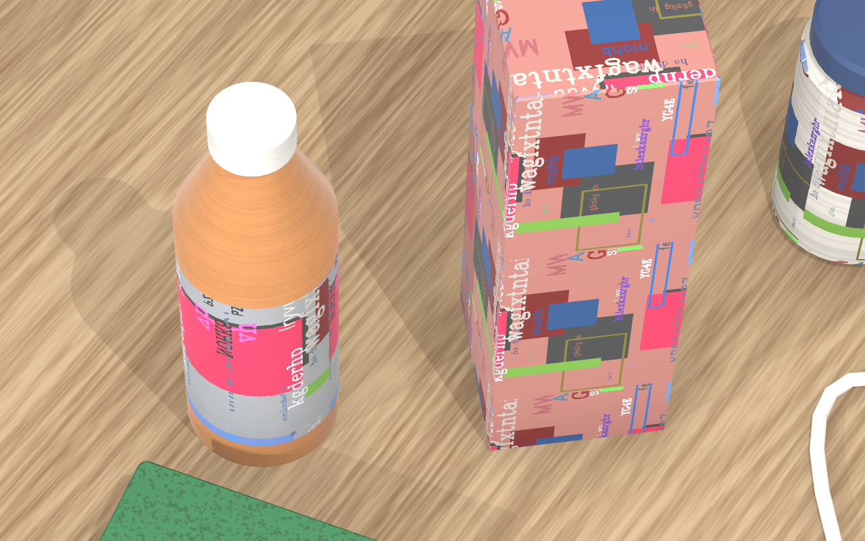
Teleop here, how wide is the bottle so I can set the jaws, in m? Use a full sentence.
In reality, the bottle is 0.056 m wide.
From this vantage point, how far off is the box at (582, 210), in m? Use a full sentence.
In camera coordinates, the box at (582, 210) has a depth of 1.017 m.
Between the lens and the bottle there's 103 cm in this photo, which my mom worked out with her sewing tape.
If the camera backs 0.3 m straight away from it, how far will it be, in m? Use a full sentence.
That would be 1.33 m.
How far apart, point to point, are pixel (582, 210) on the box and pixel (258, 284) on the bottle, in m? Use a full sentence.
A straight line from pixel (582, 210) on the box to pixel (258, 284) on the bottle would be 0.114 m long.
